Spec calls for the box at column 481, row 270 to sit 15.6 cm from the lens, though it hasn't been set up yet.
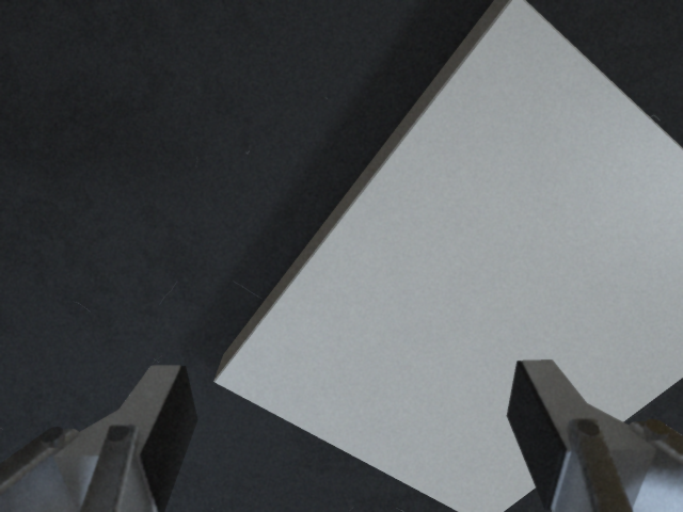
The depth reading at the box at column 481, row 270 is 22.8 cm.
